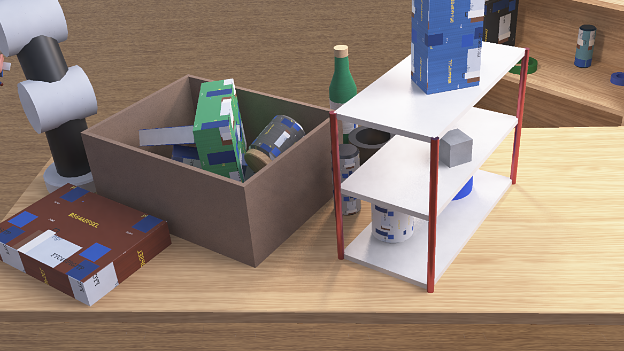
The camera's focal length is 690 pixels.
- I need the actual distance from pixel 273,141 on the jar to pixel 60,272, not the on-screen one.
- 17 inches
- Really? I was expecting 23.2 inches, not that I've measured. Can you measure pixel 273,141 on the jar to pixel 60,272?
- 17 inches
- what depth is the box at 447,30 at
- 41.6 inches
